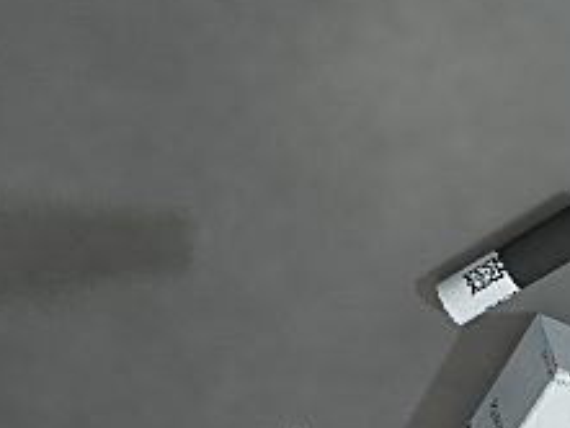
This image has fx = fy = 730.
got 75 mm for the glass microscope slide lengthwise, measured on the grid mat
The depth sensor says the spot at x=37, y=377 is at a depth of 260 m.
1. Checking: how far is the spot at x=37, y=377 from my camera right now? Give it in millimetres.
Roughly 259 mm. The 260 m figure must have the wrong number or unit.
